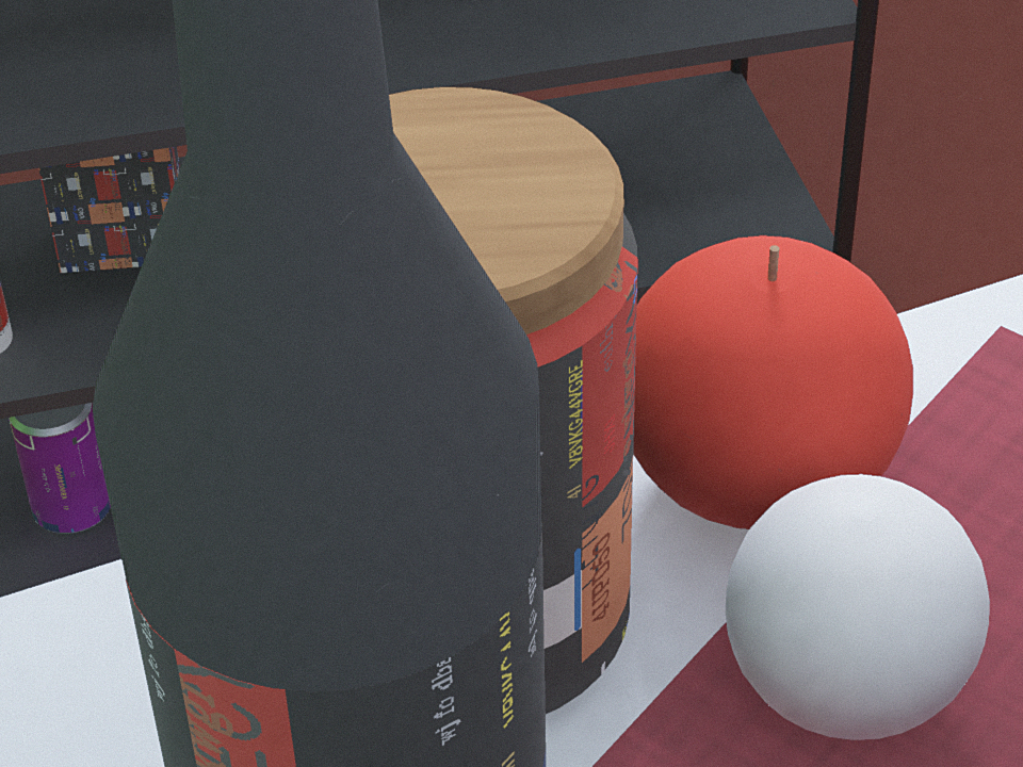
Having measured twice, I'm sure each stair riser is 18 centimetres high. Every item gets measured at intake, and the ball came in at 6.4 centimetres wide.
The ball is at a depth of 52.2 centimetres.
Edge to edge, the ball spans 6.4 centimetres.
